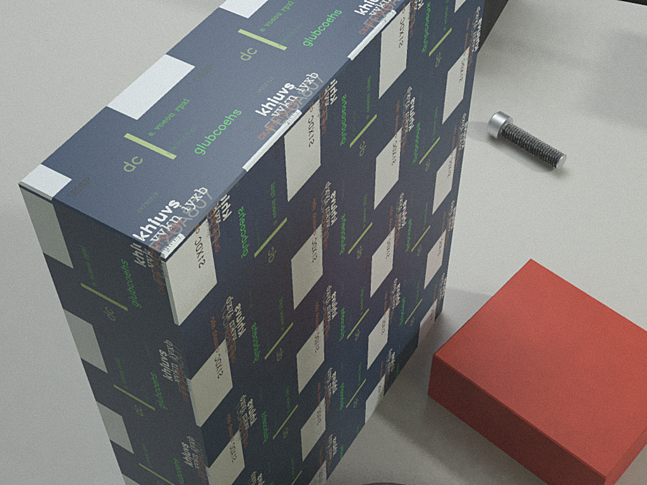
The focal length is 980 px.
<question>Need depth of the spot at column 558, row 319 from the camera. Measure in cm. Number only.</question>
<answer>55.4</answer>
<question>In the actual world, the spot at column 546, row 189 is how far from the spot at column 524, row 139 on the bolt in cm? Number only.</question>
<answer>4</answer>
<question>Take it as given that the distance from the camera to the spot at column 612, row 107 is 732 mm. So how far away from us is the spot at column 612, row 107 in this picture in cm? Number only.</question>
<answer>73.2</answer>
